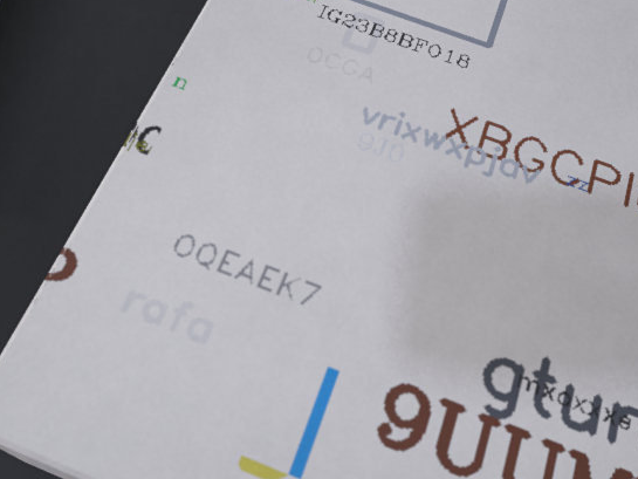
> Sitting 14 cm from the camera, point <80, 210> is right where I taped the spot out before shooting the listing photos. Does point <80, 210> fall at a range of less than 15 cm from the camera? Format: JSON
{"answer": true}
